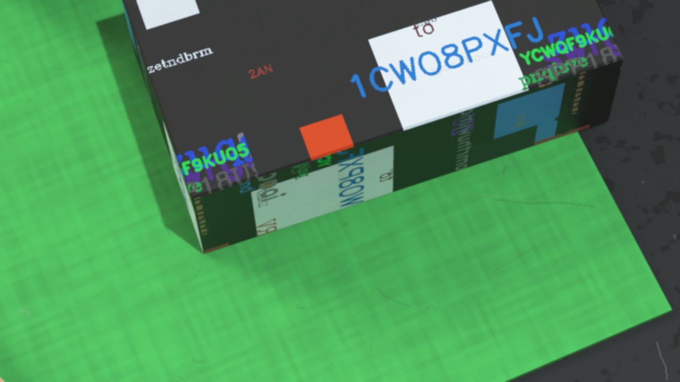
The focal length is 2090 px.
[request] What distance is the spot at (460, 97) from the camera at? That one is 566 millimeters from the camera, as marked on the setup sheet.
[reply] 566 millimeters
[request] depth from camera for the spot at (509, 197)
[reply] 601 millimeters
